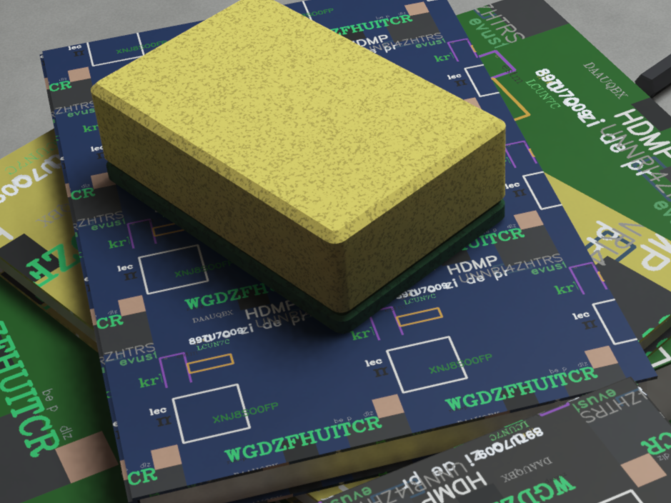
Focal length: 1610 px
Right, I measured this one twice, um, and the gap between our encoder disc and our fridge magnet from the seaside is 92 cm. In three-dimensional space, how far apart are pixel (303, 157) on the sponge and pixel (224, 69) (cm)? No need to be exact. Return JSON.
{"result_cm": 4}
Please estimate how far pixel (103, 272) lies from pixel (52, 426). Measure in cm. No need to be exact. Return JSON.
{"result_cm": 4}
